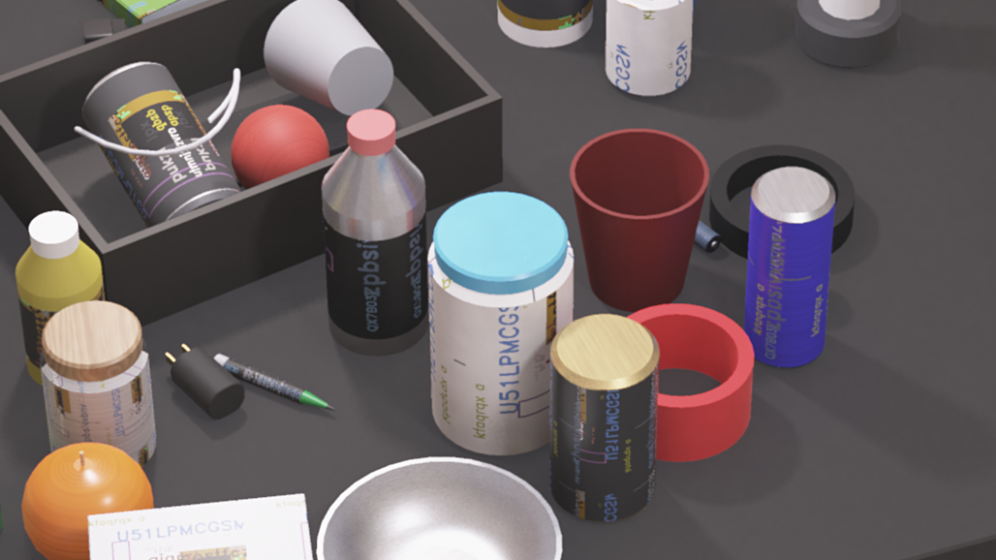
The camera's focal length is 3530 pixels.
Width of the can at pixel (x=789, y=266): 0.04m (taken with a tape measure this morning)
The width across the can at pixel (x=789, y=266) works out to 0.04m.
